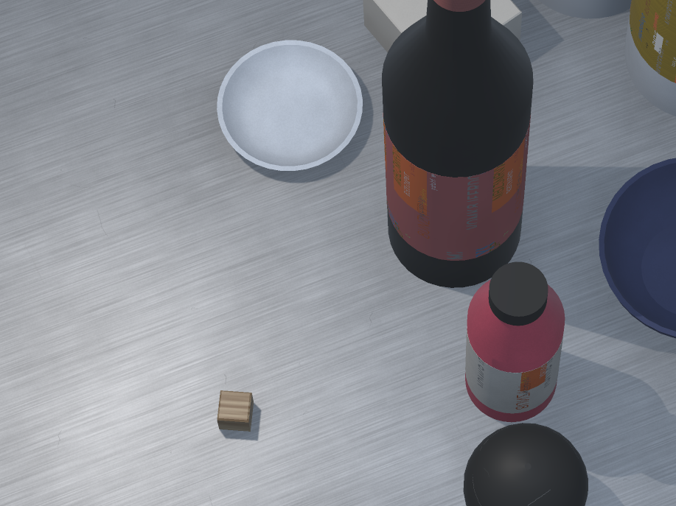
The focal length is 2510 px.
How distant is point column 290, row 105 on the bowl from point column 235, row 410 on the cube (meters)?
approx 0.19 m
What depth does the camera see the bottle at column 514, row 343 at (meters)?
Depth: 1.29 m.
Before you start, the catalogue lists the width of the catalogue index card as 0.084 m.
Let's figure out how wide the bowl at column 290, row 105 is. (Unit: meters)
Looks like 0.08 m.
